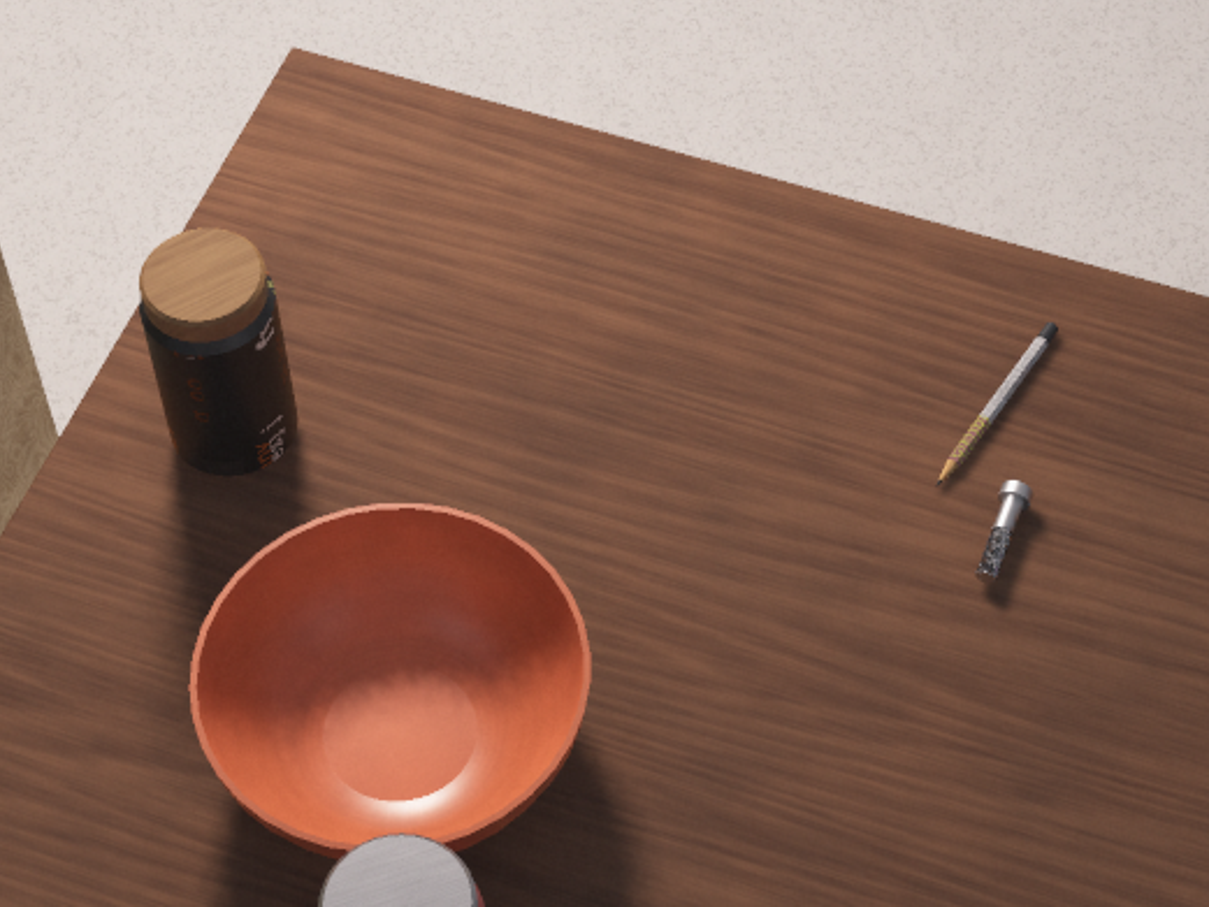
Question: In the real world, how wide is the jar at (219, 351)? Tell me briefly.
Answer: Measured across, the jar at (219, 351) comes to 0.06 meters.

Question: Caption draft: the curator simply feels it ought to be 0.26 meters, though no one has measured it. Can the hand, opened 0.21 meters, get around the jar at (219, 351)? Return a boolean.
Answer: True

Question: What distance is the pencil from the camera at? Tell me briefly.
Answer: The pencil has a depth from the camera of 1.31 meters.

